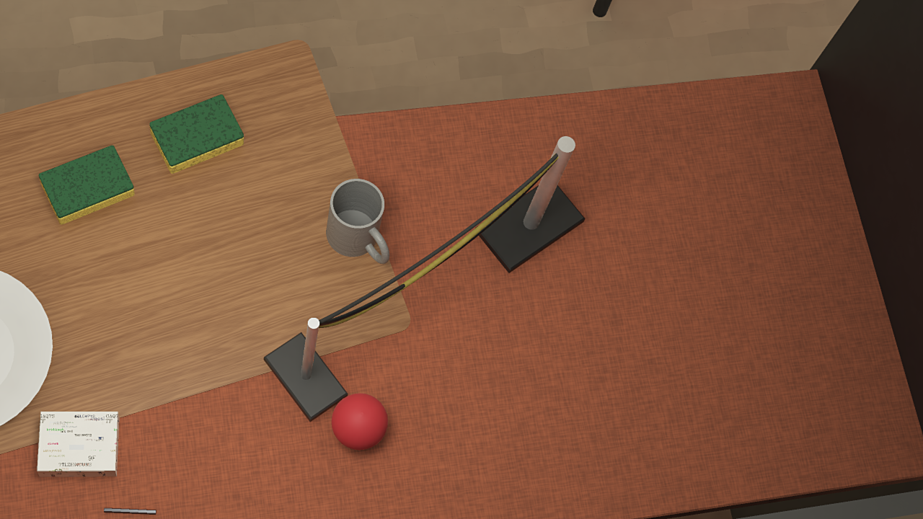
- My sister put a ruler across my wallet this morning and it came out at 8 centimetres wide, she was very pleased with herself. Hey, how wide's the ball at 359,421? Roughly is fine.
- 7 centimetres
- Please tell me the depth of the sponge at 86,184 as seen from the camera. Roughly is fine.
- 191 centimetres
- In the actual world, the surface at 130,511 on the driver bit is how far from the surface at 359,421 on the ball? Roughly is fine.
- 28 centimetres
